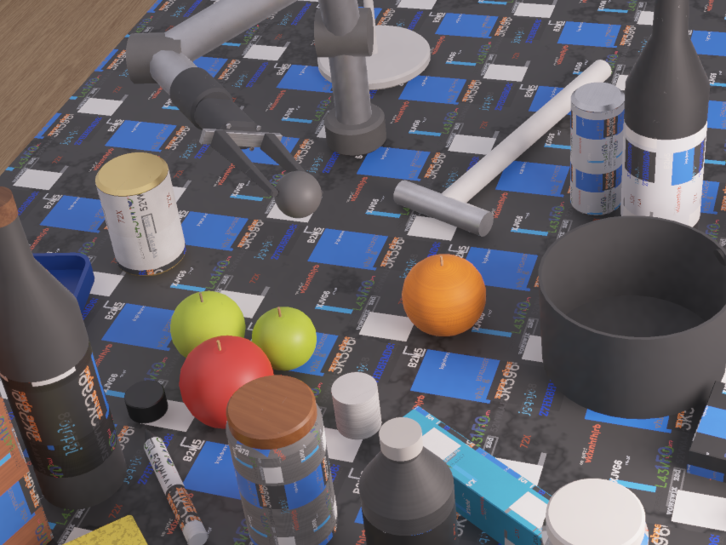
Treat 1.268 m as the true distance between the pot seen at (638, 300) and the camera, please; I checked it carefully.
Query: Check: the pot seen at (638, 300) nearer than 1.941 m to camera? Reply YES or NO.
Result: YES.
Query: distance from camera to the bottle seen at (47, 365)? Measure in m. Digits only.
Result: 1.032
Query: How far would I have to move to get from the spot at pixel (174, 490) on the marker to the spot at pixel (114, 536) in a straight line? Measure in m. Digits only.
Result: 0.071
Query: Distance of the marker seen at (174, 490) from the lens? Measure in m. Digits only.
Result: 1.116
